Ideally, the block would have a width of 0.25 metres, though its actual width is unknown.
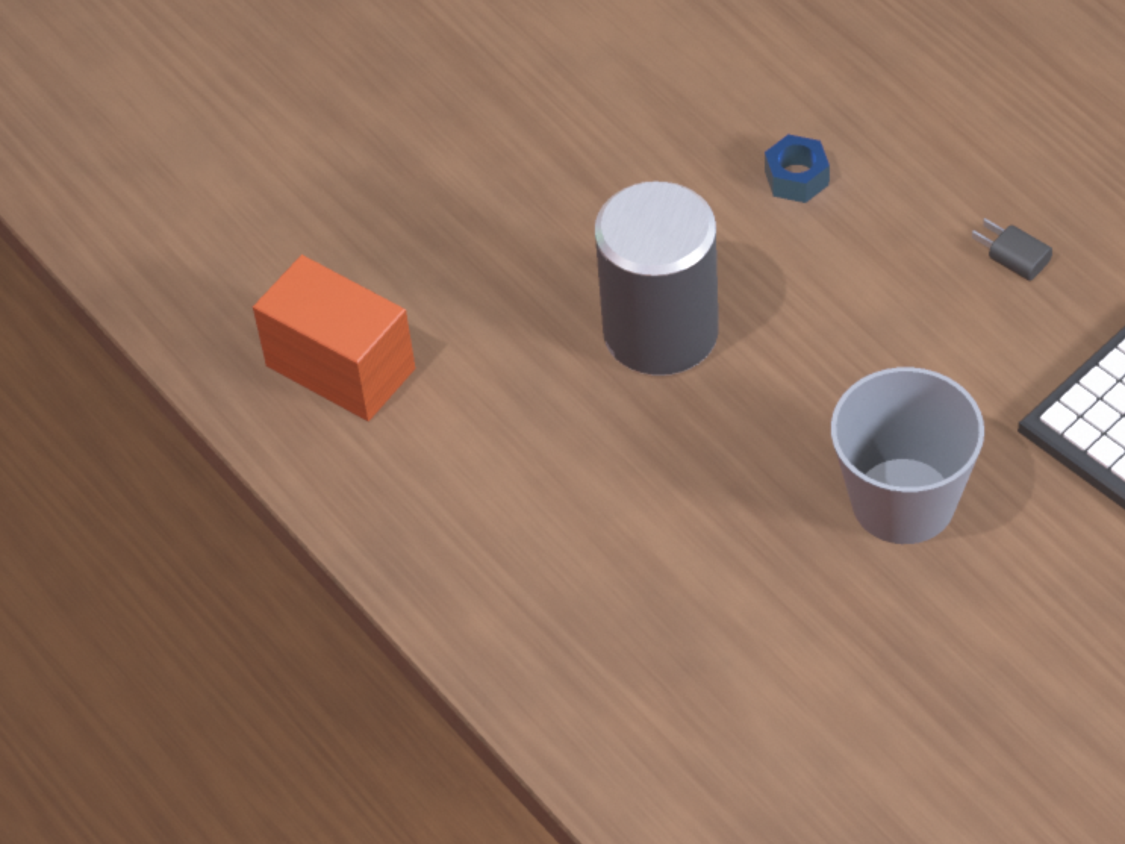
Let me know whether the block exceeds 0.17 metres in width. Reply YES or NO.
NO

